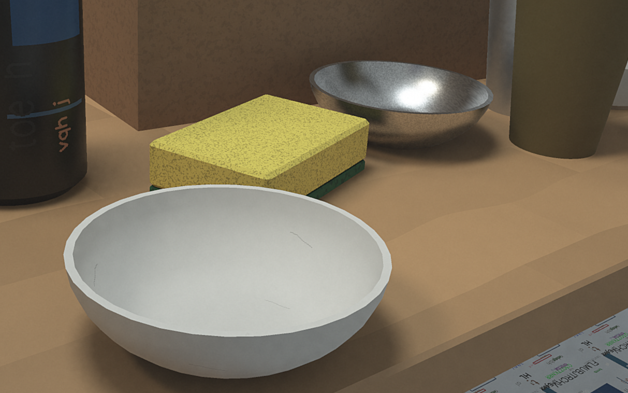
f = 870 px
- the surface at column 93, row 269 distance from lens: 316 mm
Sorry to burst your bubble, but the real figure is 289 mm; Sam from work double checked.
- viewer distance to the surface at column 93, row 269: 289 mm
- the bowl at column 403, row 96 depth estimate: 524 mm
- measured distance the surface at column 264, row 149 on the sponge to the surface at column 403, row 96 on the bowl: 166 mm
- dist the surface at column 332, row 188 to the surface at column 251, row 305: 119 mm
